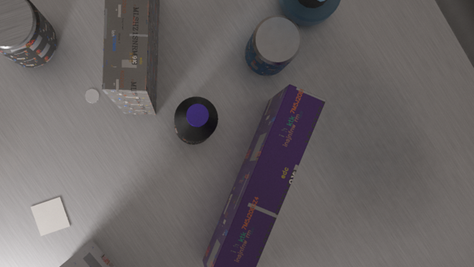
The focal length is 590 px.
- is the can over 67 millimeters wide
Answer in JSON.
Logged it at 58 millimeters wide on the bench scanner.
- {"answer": false}
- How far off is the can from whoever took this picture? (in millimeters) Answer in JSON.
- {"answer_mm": 715}
